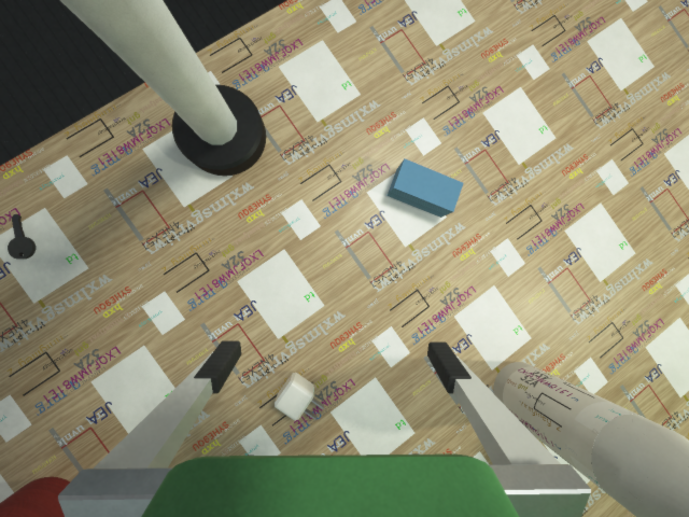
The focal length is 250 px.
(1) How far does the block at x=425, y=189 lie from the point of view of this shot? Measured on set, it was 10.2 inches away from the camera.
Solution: 10.2 inches
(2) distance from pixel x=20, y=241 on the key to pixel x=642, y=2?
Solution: 30.8 inches
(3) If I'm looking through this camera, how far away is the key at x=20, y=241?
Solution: 9.8 inches
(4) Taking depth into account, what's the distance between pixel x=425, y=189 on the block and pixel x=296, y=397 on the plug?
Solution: 9.7 inches
